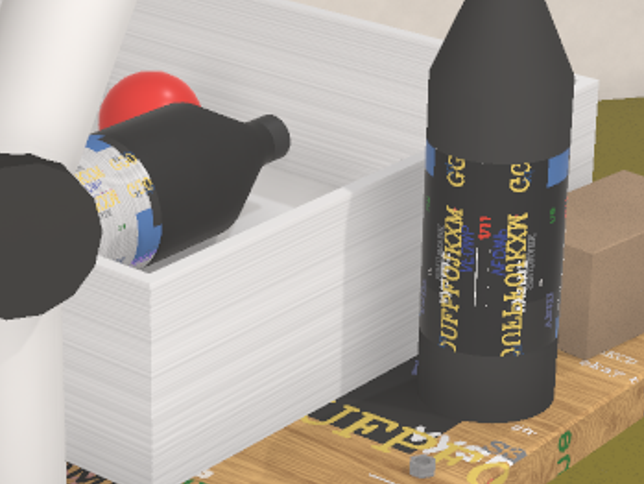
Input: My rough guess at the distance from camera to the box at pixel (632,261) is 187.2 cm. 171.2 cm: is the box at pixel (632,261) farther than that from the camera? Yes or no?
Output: no
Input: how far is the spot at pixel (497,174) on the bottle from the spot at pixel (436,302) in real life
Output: 8.6 cm
